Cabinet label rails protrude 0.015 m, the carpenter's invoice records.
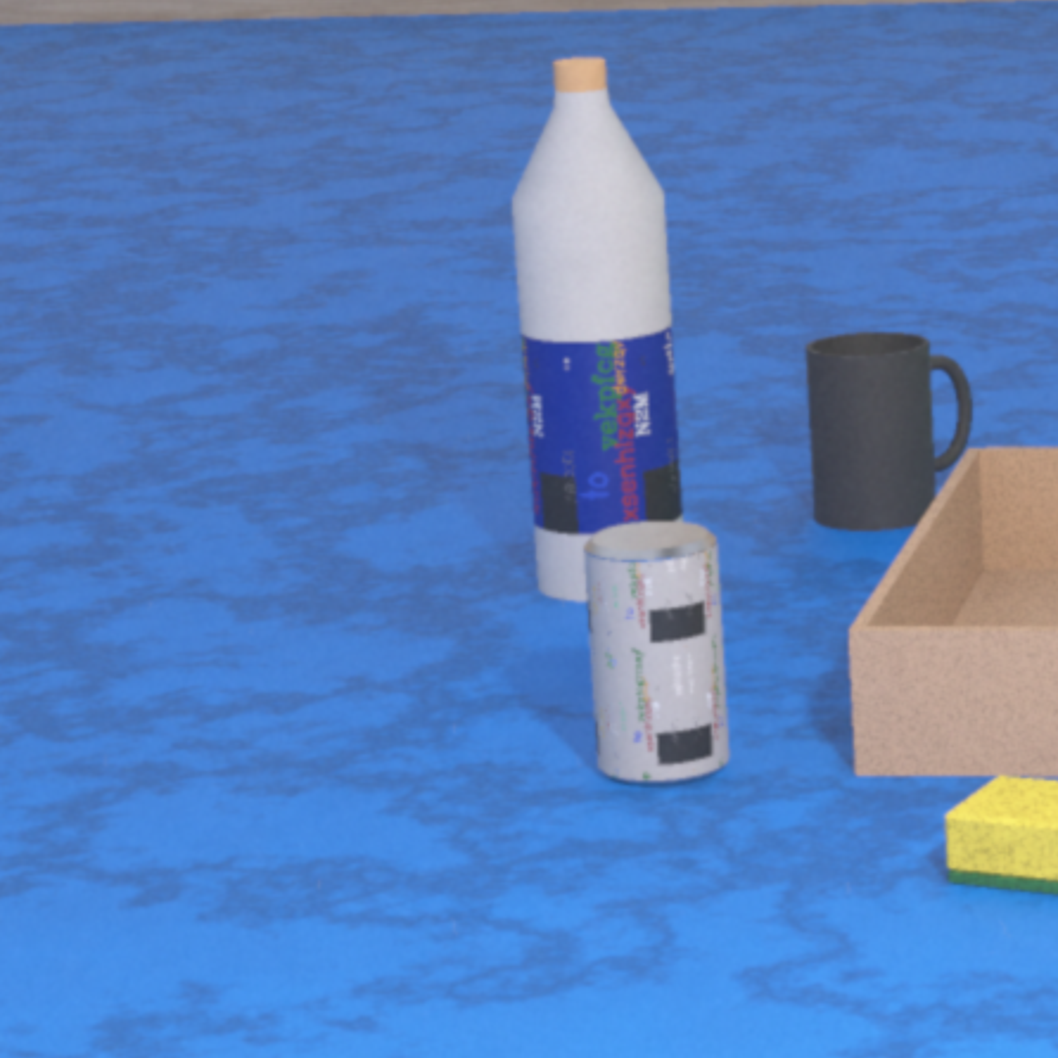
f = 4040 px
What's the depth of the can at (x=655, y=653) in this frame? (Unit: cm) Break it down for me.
True span ≈ 6.4 cm
Endpoints: (592, 658), (722, 650)
Span in pixels = √((722 - 592)² + (658 - 650)²) = 130 px
Depth = focal length · true span / span in pixels = 4040 · 6.4 / 130 = 198.9 cm
